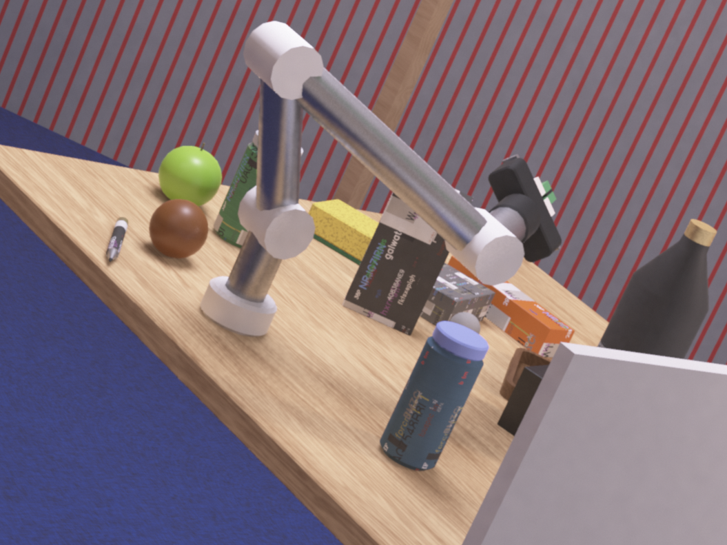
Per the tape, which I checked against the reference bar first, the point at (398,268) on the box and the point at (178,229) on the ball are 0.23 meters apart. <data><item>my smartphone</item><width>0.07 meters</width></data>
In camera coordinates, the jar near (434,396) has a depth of 1.97 meters.
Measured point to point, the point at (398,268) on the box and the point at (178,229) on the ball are 0.23 meters apart.
